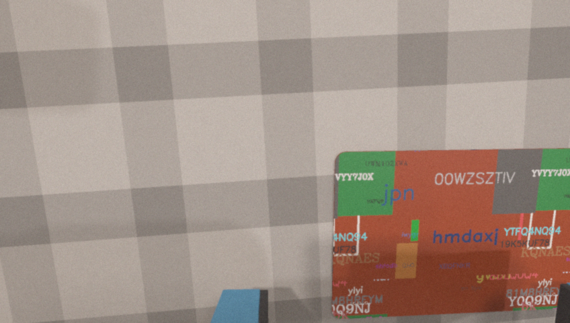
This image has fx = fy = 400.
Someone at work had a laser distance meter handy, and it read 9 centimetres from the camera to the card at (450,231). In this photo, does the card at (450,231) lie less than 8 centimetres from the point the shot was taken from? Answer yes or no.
No
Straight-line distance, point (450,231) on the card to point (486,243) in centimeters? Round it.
1
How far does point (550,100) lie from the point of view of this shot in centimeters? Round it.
9
